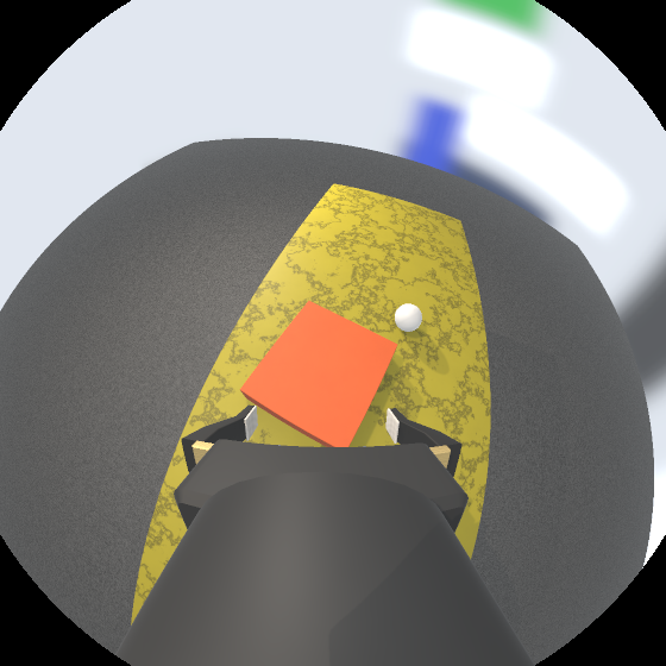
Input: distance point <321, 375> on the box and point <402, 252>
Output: Close to 17.8 in.
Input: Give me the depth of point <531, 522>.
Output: Looks like 27.7 in.
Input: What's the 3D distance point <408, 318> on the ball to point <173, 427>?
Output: roughly 42.5 in
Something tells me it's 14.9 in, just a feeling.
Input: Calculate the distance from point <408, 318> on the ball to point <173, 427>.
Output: Just about 42.5 in.
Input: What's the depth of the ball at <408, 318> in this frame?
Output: Roughly 17.7 in.
